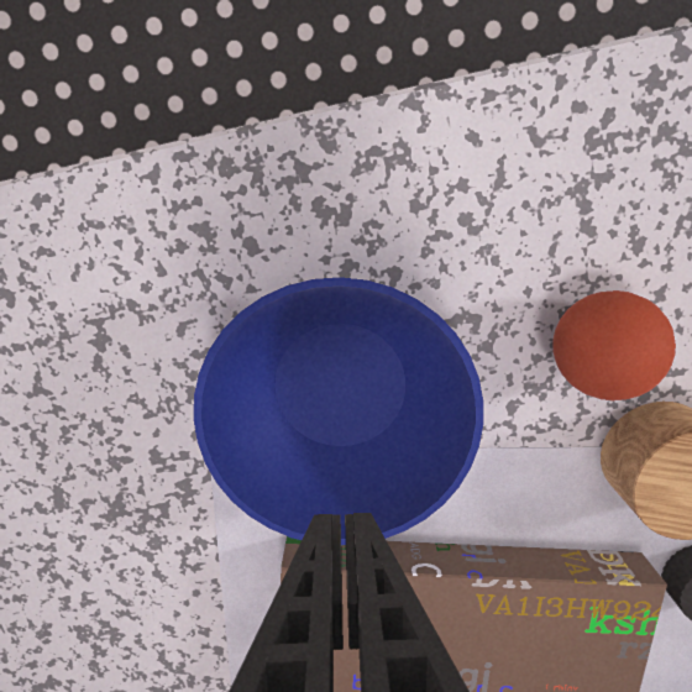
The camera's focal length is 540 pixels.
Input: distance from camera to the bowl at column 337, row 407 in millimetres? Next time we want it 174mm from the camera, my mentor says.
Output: Approx. 237mm.
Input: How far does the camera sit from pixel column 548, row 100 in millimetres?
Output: Approx. 205mm.
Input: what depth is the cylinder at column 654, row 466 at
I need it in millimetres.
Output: Approx. 214mm.
